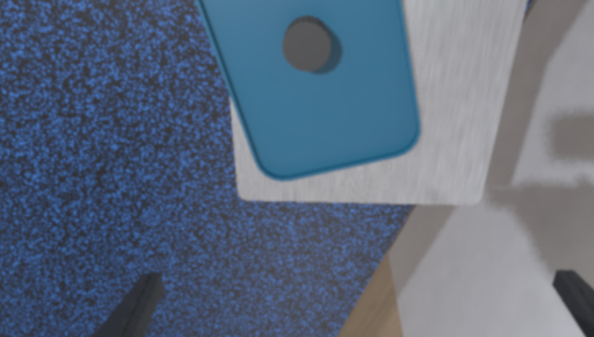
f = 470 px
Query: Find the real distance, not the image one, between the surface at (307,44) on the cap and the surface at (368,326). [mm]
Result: 1436
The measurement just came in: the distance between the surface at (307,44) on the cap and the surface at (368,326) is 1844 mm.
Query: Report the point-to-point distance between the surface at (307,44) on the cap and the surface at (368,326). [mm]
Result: 1844
